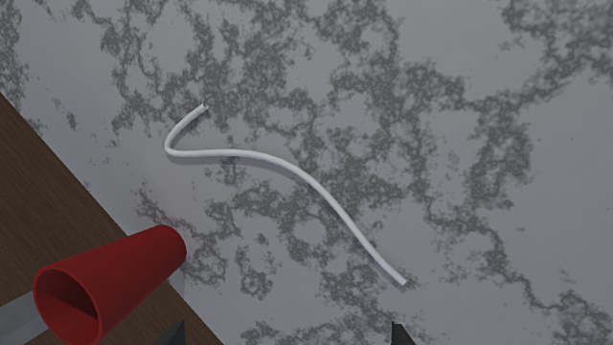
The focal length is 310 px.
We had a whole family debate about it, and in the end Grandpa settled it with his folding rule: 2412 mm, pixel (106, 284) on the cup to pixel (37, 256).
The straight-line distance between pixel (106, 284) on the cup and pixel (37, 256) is 2412 mm.
